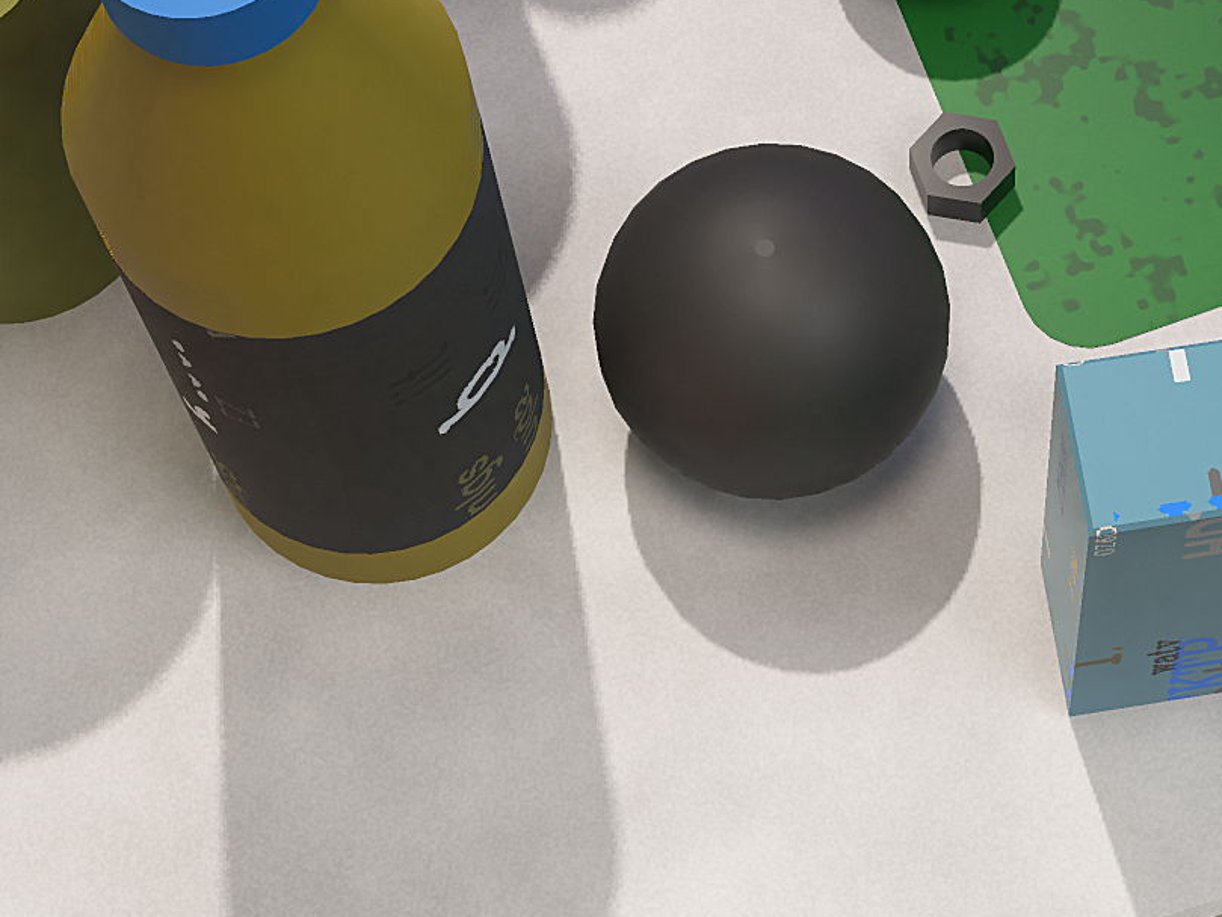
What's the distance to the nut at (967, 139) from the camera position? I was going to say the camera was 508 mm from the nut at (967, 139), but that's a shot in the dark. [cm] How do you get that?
Actual span ≈ 1.8 cm
Opposite edges: (909, 159), (1014, 175)
Span in the image = sqrt((1014 - 909)^2 + (175 - 159)^2) = 106 px
Focal length ≈ 3750 px
Depth = focal length * actual span / span in the image = 3750 * 1.8 / 106 = 63.7 cm
